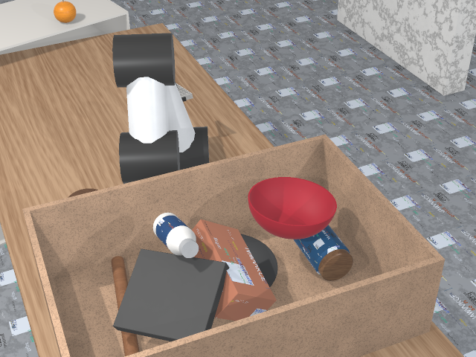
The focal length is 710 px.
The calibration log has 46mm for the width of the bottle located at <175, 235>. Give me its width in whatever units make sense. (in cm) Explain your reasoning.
Real size = 4.6 cm (your figure)
Answer: 4.6 cm
